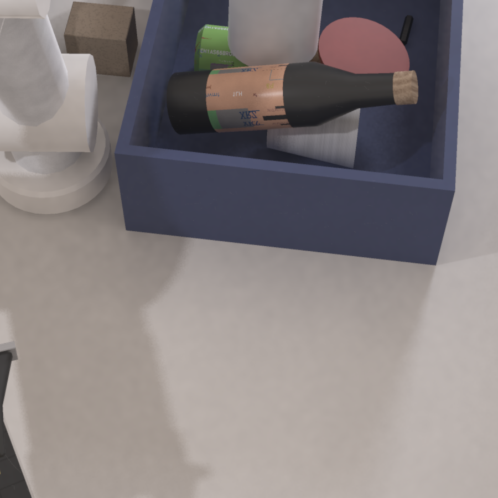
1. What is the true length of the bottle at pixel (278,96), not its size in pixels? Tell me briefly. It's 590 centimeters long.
It looks closer to 23.5 centimeters, so I'd double-check that 590 centimeters.
